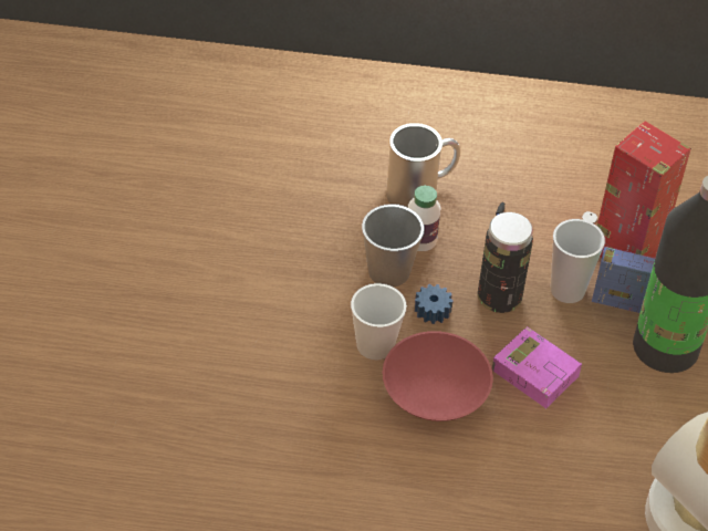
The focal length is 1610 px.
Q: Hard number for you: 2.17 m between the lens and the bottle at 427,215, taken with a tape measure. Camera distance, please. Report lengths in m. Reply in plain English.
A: 2.17 m, going by the figure you gave.
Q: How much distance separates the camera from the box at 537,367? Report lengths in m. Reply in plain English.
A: The camera is 2.06 m from the box at 537,367.
